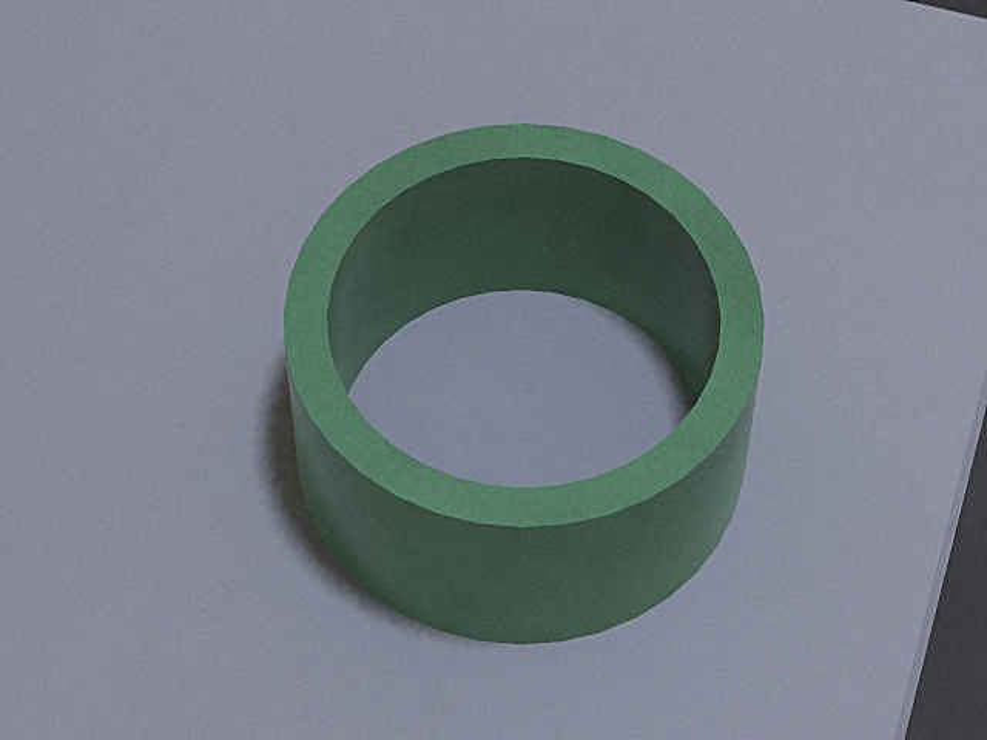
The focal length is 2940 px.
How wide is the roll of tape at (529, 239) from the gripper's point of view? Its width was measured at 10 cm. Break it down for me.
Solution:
Physical span = 10.0 cm (your figure)
No estimate is needed, so the answer is 10.0 cm.
